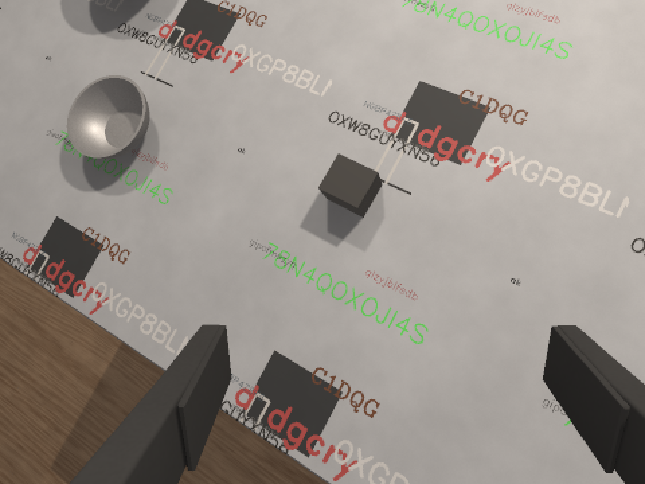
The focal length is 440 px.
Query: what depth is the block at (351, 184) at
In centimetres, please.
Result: 36.4 cm
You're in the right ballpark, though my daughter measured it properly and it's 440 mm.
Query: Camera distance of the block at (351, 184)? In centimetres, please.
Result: 44 cm
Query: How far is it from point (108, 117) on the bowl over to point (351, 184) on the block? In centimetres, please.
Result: 34.7 cm
